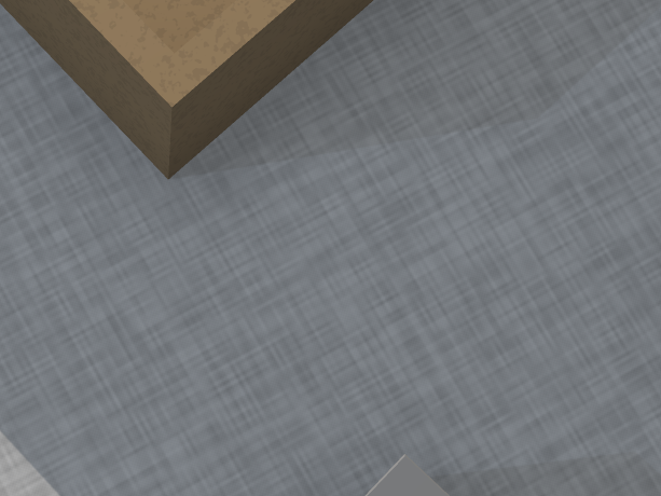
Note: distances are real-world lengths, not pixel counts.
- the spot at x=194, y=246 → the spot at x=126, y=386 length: 0.05 meters
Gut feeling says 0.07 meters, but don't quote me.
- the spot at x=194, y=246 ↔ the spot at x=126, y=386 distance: 0.05 meters
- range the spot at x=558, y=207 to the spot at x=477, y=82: 0.05 meters
